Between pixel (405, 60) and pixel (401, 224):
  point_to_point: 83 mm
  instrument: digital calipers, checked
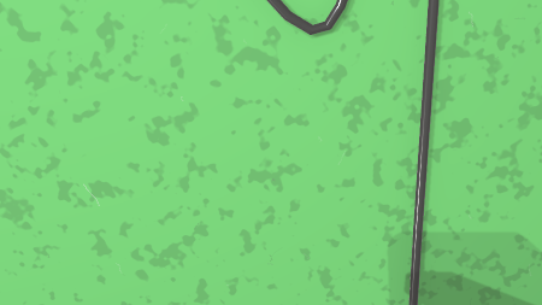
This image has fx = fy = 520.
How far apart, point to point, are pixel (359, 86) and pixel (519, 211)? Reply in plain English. I get 105 mm.
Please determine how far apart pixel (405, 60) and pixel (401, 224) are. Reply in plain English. It comes to 83 mm.
